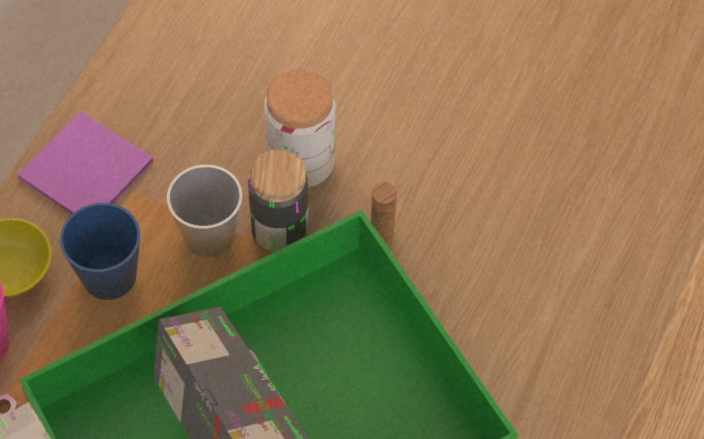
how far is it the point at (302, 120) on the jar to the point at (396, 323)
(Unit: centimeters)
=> about 24 cm
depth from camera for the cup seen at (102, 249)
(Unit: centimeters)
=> about 171 cm
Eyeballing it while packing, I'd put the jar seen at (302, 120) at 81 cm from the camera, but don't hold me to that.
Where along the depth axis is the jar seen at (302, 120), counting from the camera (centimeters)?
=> about 166 cm
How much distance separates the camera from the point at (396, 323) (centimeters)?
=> about 168 cm
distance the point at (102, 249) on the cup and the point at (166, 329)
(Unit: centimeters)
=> about 23 cm
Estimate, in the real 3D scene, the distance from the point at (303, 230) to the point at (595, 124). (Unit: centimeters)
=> about 38 cm
